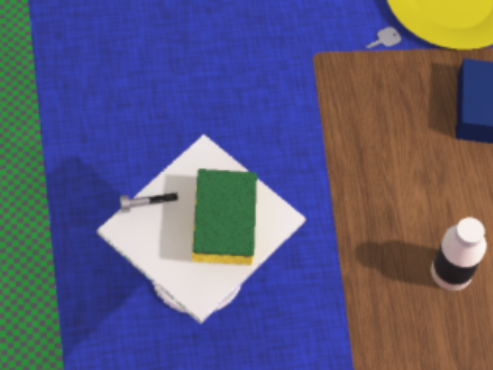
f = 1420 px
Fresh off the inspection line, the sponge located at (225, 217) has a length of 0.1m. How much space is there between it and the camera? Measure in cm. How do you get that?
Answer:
Real span = 10.0 cm (from the question)
Endpoints: (222, 263), (228, 171)
Span in pixels = sqrt((228 - 222)**2 + (263 - 171)**2) = 92 px
Distance = focal length * real span / span in pixels = 1420 * 10.0 / 92 = 154.3 cm
